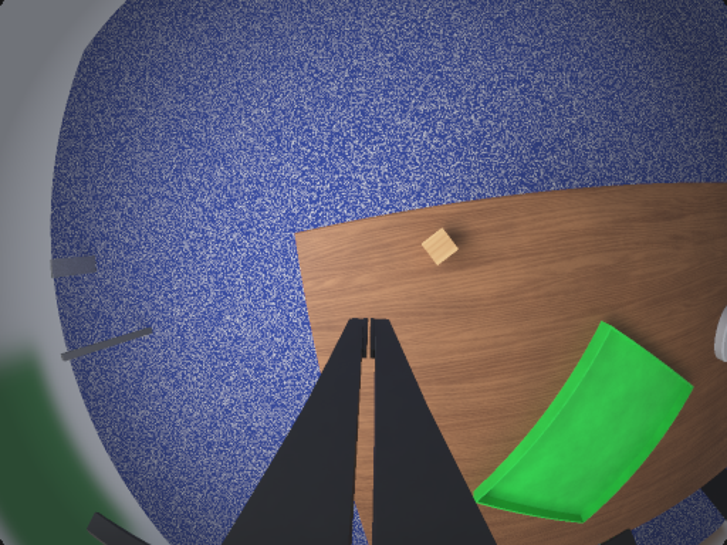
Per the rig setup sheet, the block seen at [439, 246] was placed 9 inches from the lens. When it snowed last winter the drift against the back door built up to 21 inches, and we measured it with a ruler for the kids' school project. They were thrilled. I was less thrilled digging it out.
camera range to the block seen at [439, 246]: 9 inches
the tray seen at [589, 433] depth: 8.6 inches
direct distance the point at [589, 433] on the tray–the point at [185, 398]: 73.4 inches
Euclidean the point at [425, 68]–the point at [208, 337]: 61.7 inches
